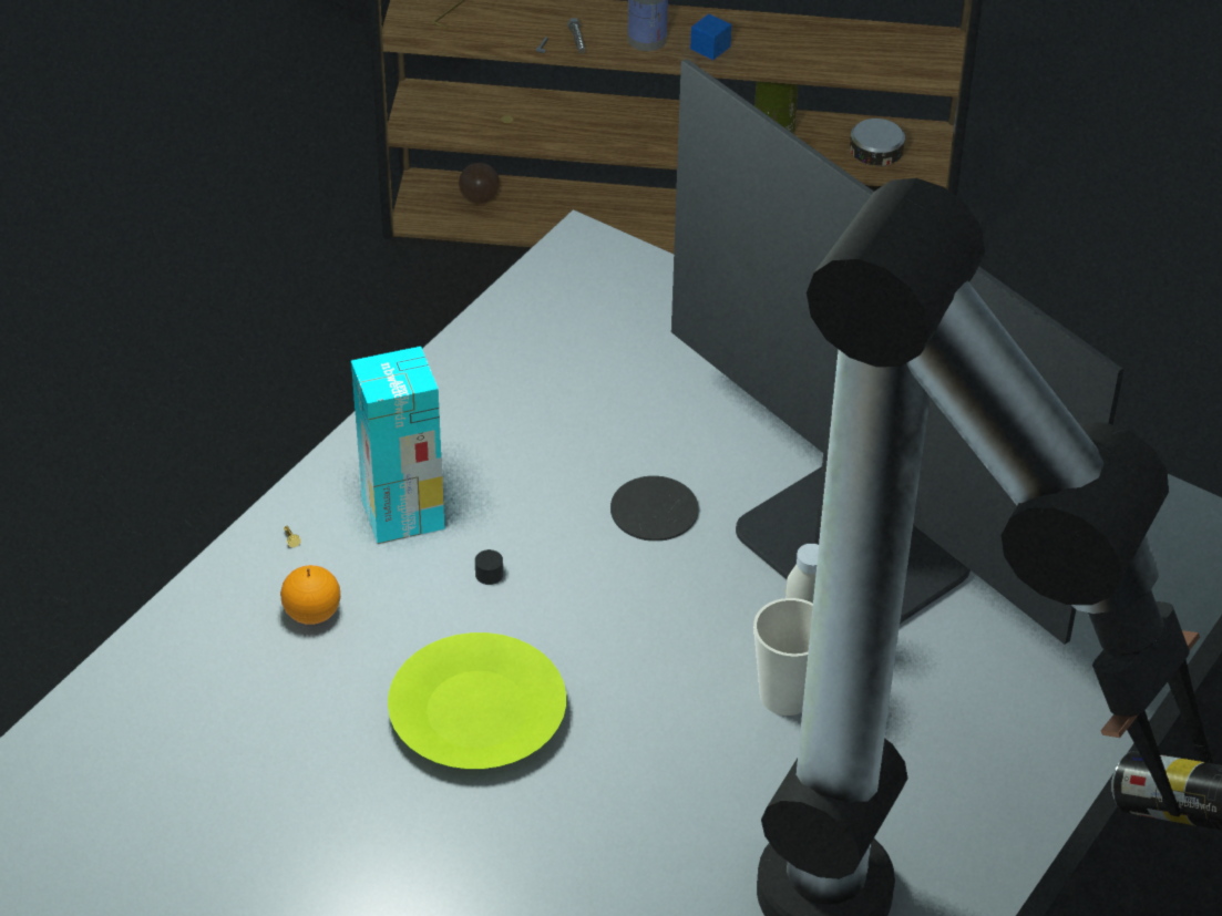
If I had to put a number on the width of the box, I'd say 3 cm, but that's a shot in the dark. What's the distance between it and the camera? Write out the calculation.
Physical span ≈ 8.5 cm
Endpoints: (358, 448), (440, 442)
Span in pixels = √((440 - 358)² + (448 - 442)²) = 82 px
Focal length ≈ 2710 px
Distance from the camera = focal length × physical span / span in pixels = 2710 × 8.5 / 82 = 280.9 cm
